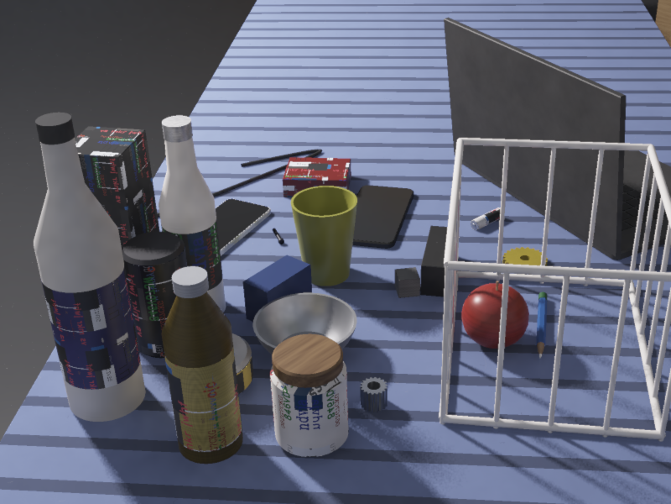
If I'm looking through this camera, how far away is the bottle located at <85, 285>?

approx. 853 mm

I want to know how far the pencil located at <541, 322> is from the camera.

approx. 1035 mm

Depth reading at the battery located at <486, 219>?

approx. 1232 mm

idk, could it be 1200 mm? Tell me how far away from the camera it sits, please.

approx. 1232 mm

